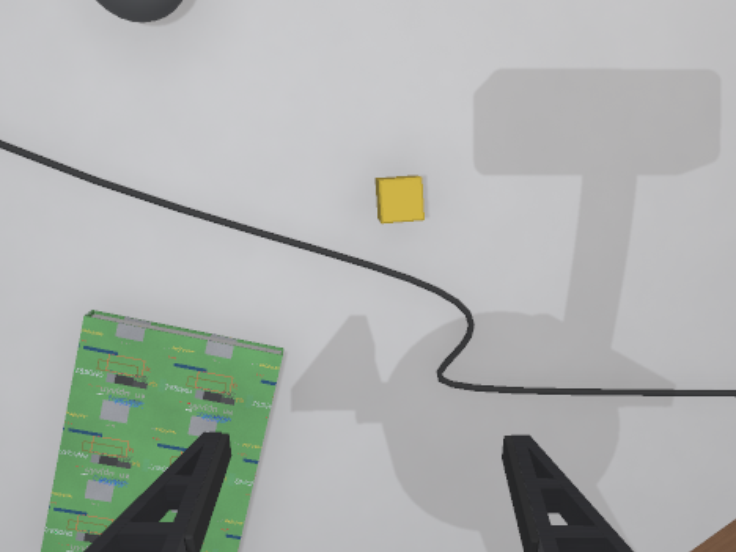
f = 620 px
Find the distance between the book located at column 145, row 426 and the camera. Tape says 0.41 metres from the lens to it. 0.41 metres
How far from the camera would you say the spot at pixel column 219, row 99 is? around 0.385 metres
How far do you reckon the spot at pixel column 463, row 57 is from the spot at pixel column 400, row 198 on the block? around 0.103 metres
